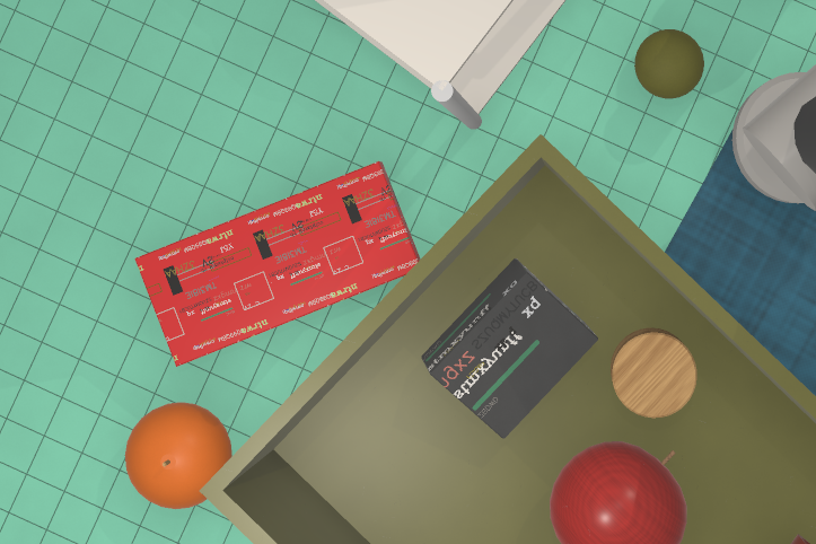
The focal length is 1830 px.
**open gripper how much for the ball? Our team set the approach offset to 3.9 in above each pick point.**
1.6 in.

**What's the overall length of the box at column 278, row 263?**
6.4 in.

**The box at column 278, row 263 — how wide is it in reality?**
2.8 in.

